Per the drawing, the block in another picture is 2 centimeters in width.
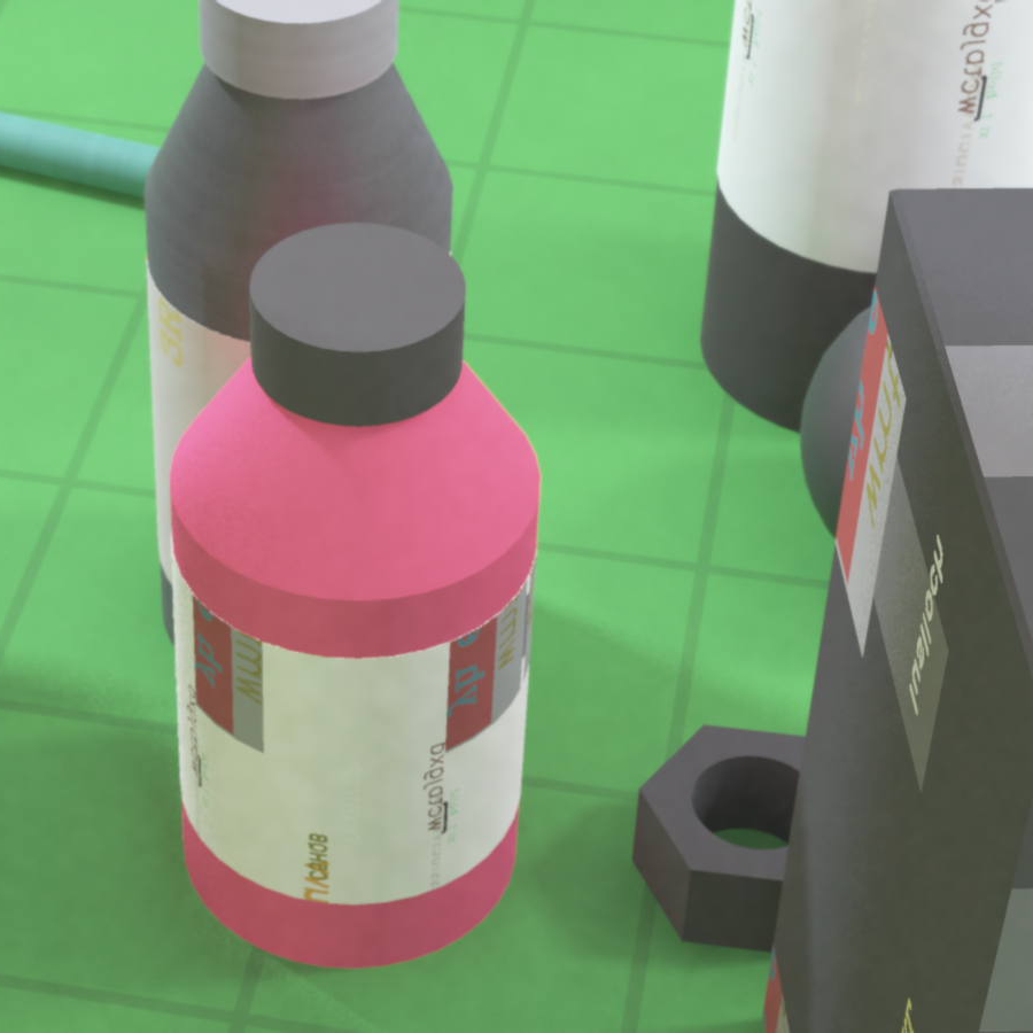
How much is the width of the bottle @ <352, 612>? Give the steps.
Distance ≈ 44.0 cm
Endpoints: (173, 595), (533, 595)
Size in pixels = 533 - 173 = 360 px
Focal length ≈ 3000 px
Physical size = distance * size in pixels / focal length = 44.0 * 360 / 3000 = 5.3 cm
